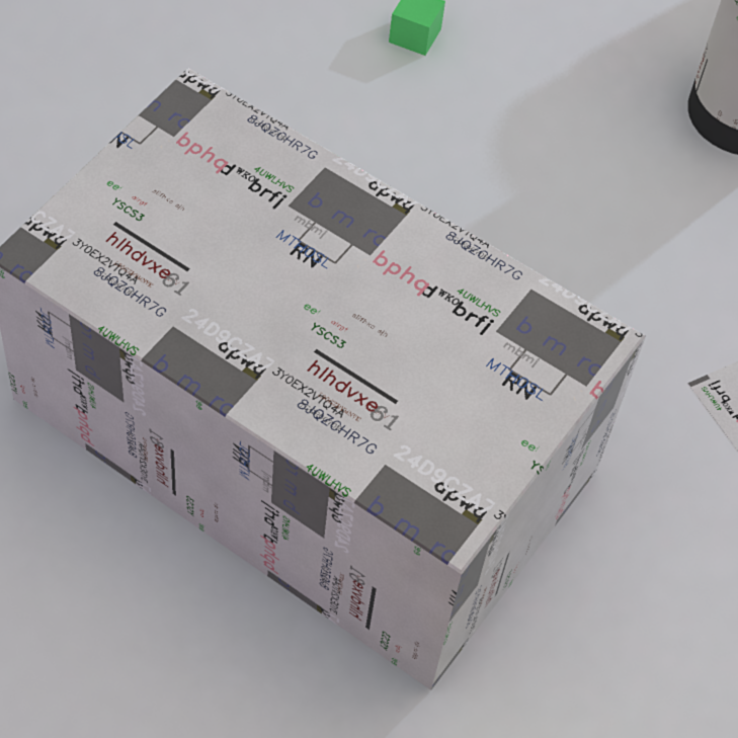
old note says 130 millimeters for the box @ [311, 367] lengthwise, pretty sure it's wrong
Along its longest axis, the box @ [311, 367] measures 212 millimeters.
